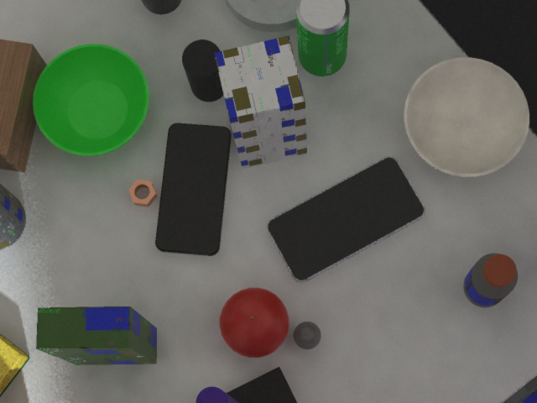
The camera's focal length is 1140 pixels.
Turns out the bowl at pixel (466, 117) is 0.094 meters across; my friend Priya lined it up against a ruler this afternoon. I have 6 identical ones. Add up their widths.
That comes to 0.564 meters.
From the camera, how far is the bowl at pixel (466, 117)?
Depth: 0.892 meters.
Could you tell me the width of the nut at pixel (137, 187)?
0.018 meters
